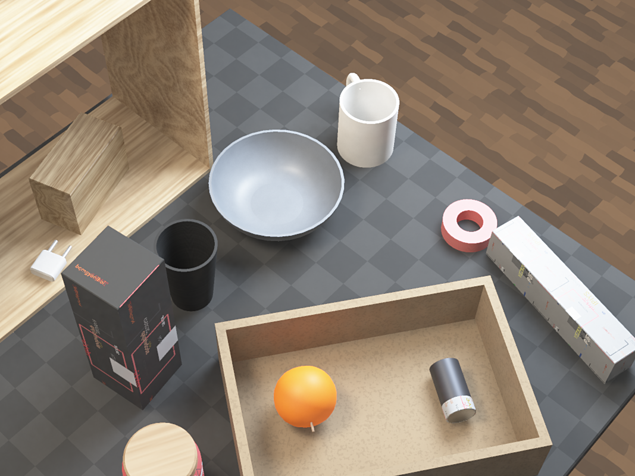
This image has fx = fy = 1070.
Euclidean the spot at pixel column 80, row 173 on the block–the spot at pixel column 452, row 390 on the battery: 479 millimeters
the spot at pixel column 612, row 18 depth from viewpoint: 2489 millimeters
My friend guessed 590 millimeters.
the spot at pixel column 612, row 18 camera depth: 2489 millimeters
